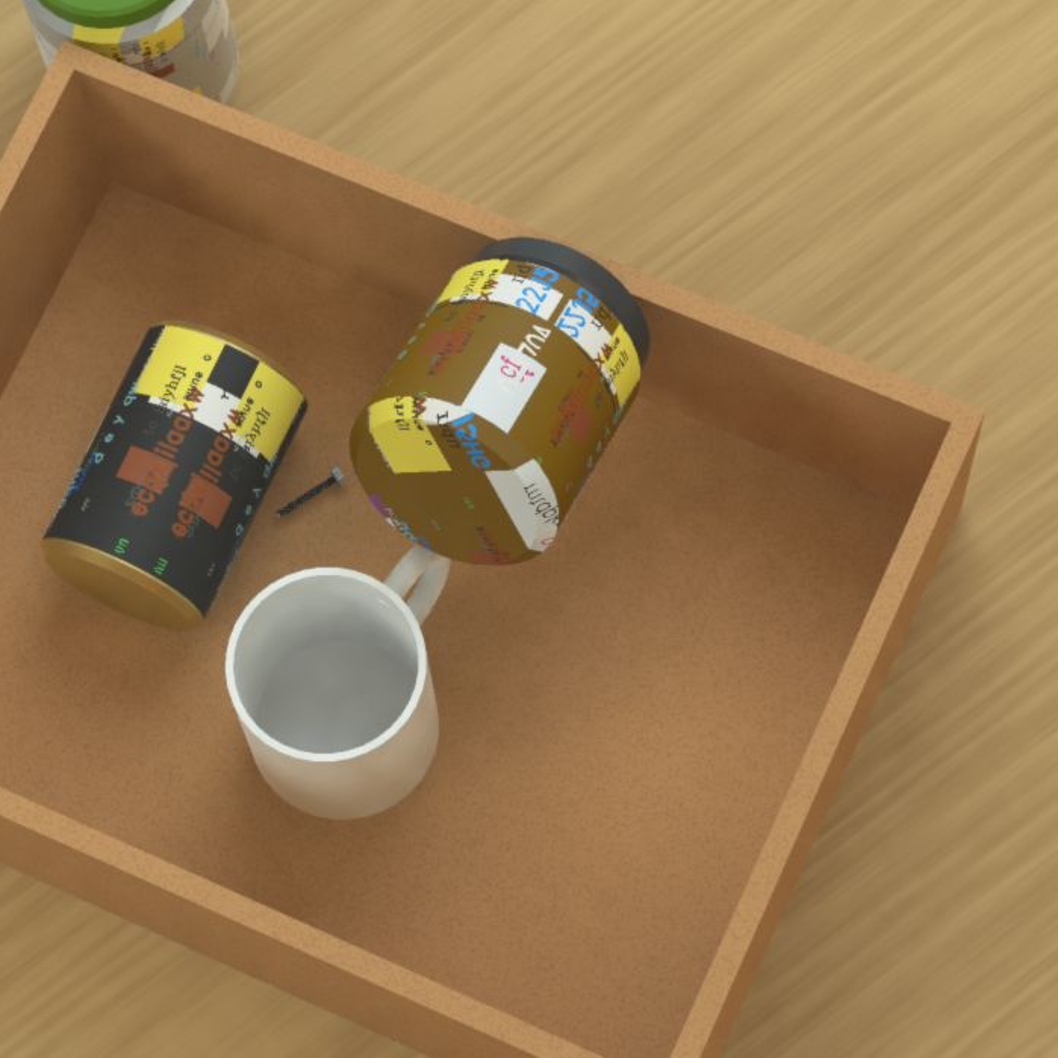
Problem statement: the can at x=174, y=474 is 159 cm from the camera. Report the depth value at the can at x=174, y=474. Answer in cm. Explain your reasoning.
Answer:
Distance from the camera ~ 159.0 cm (given)
So the depth is 159.0 cm.
